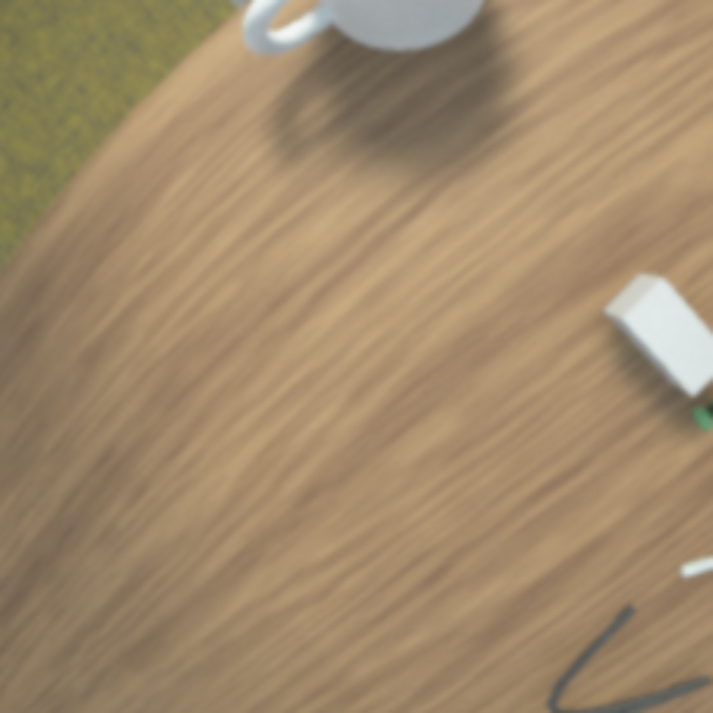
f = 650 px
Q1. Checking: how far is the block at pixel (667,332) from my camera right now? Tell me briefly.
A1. Roughly 263mm.

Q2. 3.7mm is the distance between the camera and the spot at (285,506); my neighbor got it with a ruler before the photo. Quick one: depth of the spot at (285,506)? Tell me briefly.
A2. It looks closer to 331mm, so I'd double-check that 3.7mm.

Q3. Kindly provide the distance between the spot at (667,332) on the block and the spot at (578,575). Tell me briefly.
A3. That's roughly 145mm.

